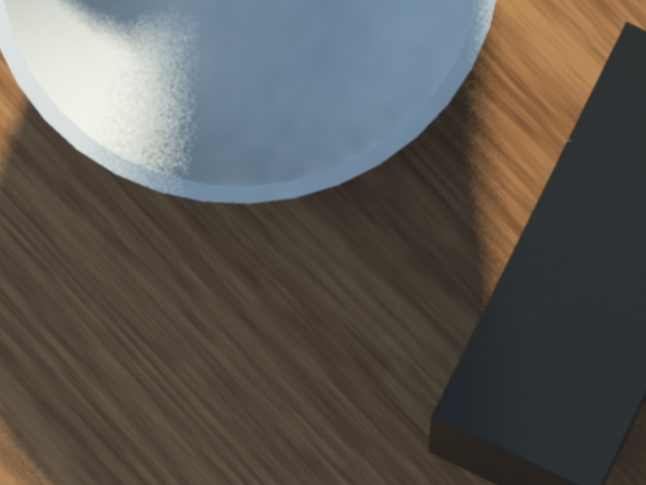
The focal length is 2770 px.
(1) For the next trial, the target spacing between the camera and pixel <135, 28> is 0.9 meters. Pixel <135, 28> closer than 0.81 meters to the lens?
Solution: yes
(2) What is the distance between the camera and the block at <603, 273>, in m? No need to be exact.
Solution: around 0.45 meters
